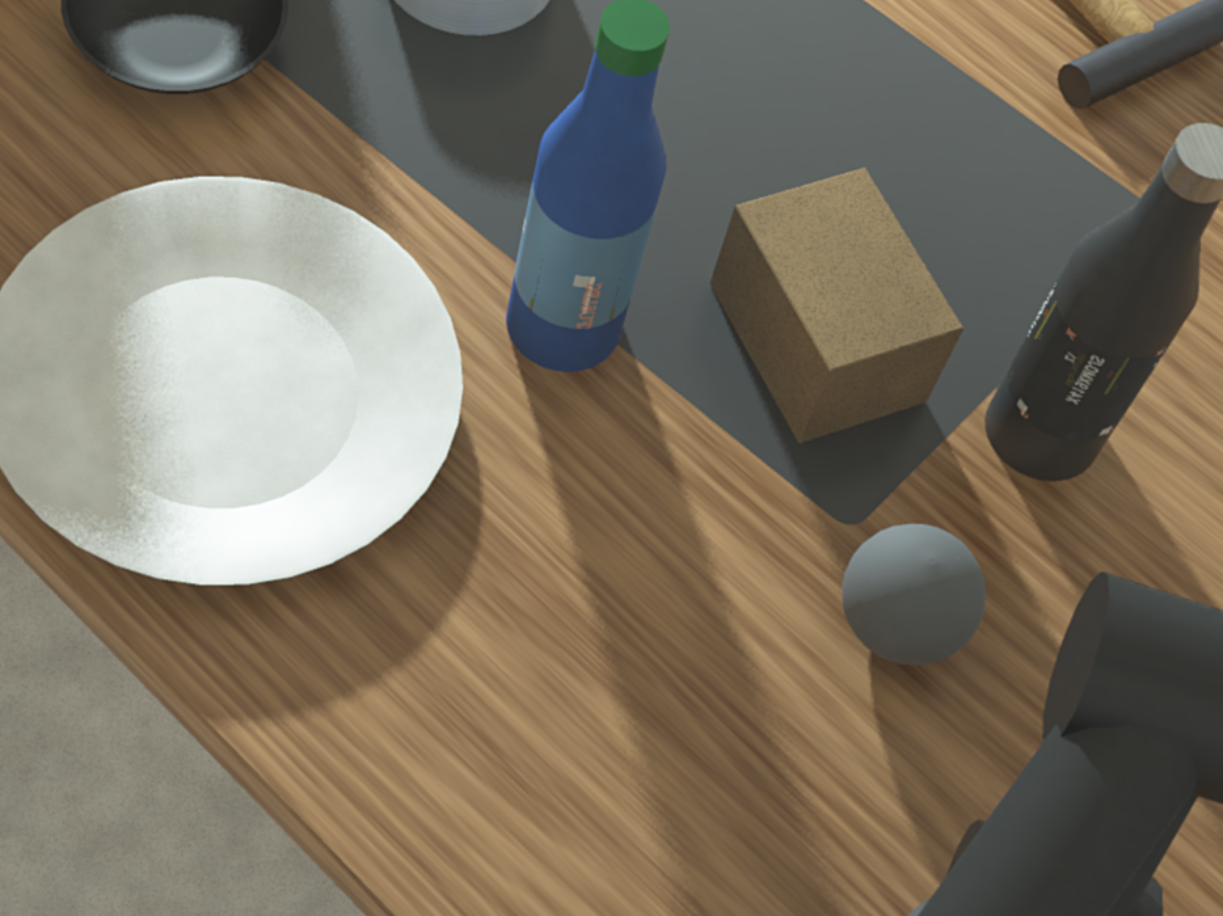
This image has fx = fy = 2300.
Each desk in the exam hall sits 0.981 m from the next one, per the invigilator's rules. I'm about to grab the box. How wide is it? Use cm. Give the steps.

Depth: about 116.2 cm
Edge pixels: (747, 350), (917, 255)
Size in pixels = sqrt((917 - 747)^2 + (350 - 255)^2) = 195 px
Actual size = depth * size in pixels / focal length = 116.2 * 195 / 2300 = 9.9 cm
